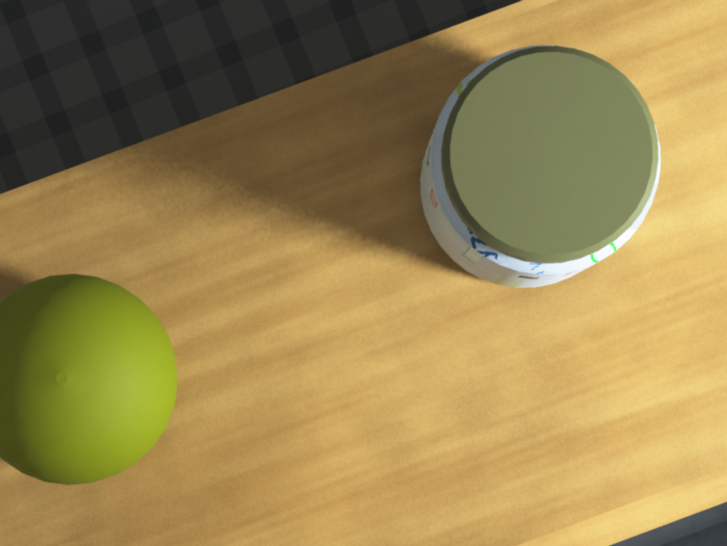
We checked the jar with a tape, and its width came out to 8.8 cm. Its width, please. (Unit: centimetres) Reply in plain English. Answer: The physical width of the jar comes out to 8.8 cm.
